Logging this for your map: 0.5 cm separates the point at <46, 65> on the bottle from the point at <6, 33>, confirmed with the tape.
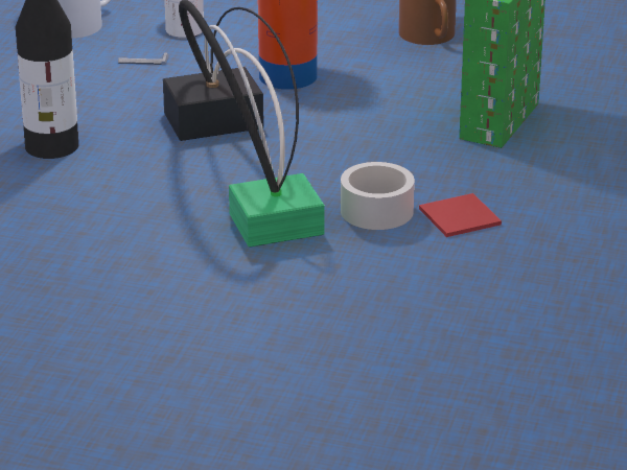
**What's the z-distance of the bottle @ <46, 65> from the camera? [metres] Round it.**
around 2.6 m

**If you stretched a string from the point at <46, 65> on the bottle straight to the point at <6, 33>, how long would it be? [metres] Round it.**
Roughly 0.5 m. The 0.5 cm figure must have the wrong number or unit.

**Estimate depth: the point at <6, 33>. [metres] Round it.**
around 3.1 m

